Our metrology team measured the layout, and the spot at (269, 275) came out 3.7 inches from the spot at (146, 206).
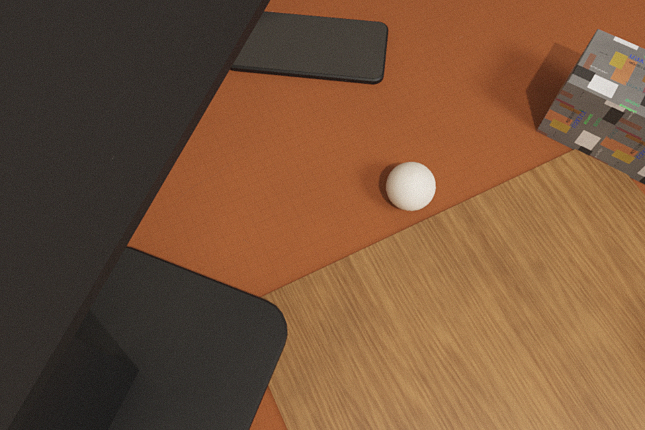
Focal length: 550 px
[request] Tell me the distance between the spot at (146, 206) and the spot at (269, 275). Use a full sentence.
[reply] The direct distance between the spot at (146, 206) and the spot at (269, 275) works out to 3.7 inches.
